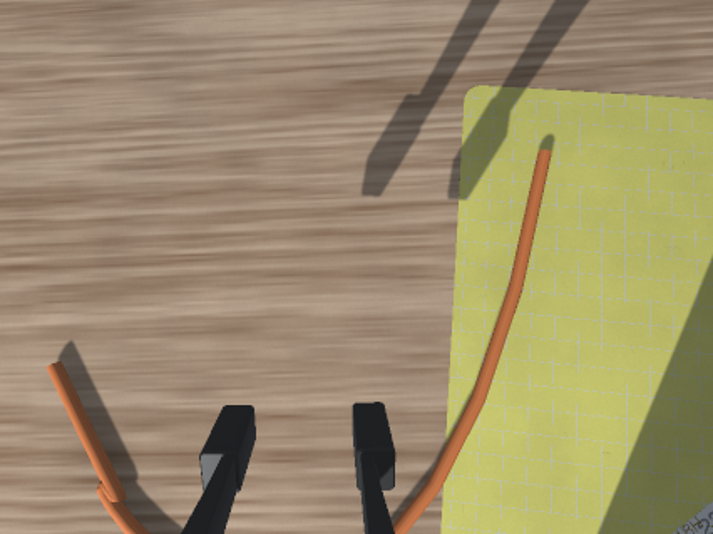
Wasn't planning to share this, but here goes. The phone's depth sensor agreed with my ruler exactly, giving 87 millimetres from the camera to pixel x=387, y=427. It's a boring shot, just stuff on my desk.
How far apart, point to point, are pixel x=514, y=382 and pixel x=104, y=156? 177 millimetres
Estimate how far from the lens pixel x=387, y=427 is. 87 millimetres
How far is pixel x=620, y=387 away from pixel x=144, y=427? 168 millimetres
